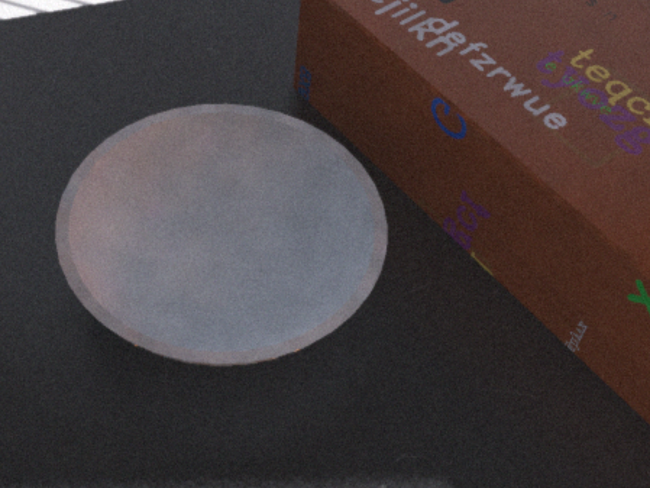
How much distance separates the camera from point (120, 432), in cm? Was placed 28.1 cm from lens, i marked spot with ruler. 28.1 centimetres.
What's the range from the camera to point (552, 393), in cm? 30.1 centimetres.
